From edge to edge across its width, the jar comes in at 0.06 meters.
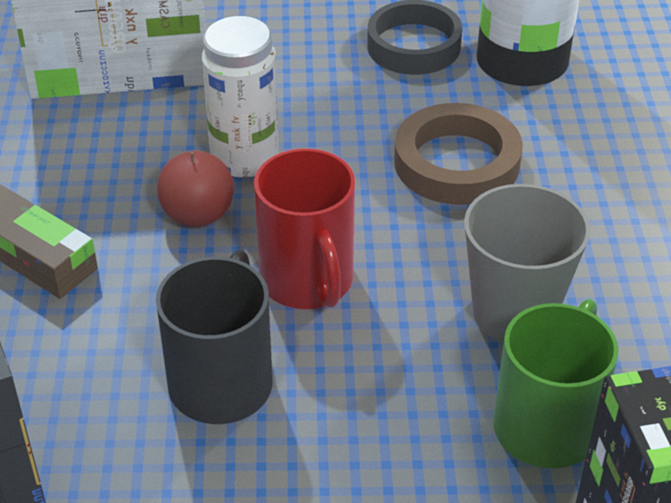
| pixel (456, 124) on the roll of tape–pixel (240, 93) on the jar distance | 0.217 meters. |
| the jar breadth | 0.06 meters. |
